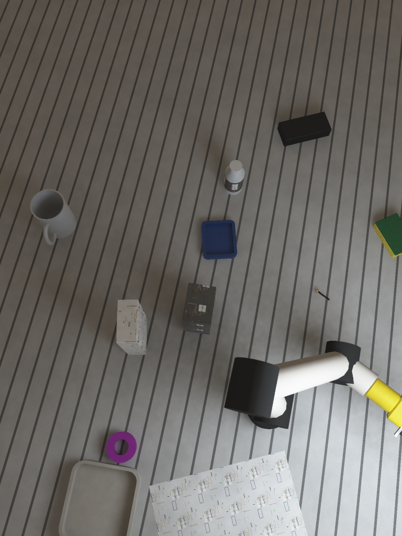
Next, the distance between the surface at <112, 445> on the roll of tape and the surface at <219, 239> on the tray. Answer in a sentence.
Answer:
From the surface at <112, 445> on the roll of tape to the surface at <219, 239> on the tray it is 0.527 metres.
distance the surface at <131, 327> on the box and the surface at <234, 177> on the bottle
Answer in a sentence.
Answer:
As the crow flies, the surface at <131, 327> on the box to the surface at <234, 177> on the bottle is 0.445 metres.
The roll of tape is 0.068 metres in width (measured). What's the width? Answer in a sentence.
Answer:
The width of the roll of tape is 0.068 metres.
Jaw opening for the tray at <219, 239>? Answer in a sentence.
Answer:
For the tray at <219, 239>, the width is 0.088 metres.
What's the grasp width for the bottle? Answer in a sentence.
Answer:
The physical width of the bottle comes out to 0.048 metres.
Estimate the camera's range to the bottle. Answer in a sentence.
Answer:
The bottle has a depth from the camera of 1.244 metres.
